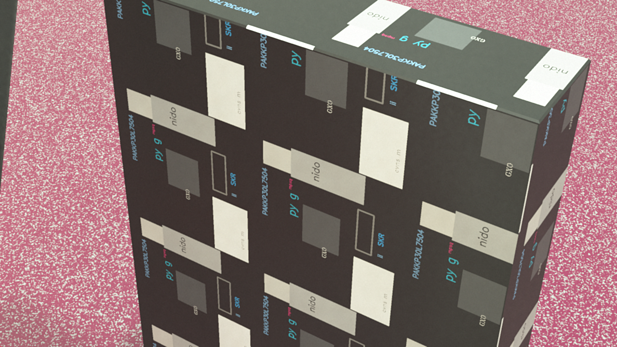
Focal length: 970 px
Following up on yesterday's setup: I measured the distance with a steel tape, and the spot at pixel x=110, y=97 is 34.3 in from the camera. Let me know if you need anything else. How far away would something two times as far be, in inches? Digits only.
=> 68.6
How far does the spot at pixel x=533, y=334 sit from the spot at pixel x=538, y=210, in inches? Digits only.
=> 10.9
